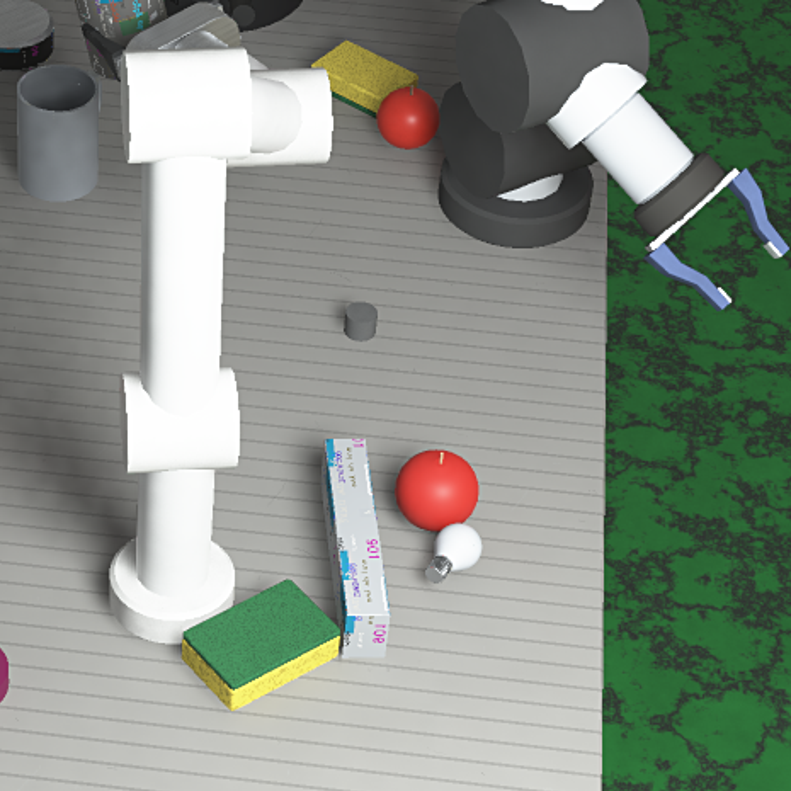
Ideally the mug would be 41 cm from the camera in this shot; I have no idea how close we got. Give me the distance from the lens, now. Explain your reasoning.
True size: about 7.4 cm
Endpoints: (17, 133), (97, 133)
Size in the image = 97 - 17 = 80 px
Focal length: about 2570 px
Depth = focal length * true size / size in the image = 2570 * 7.4 / 80 = 237.7 cm
